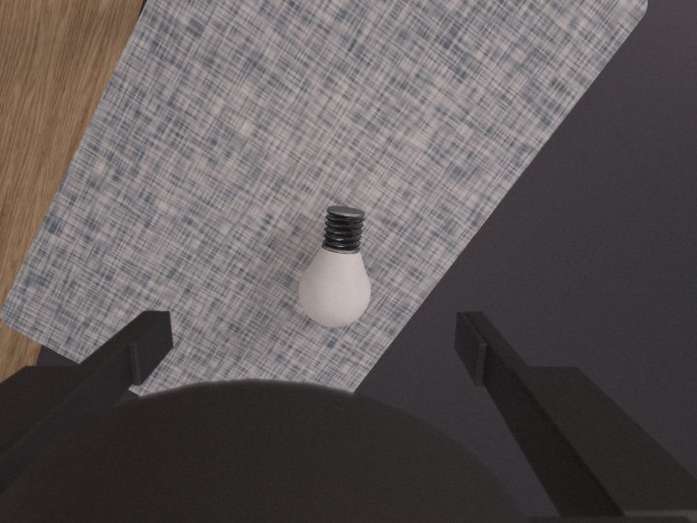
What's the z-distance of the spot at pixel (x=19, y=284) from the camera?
About 313 millimetres
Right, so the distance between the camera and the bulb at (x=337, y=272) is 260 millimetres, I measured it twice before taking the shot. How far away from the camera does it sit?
260 millimetres
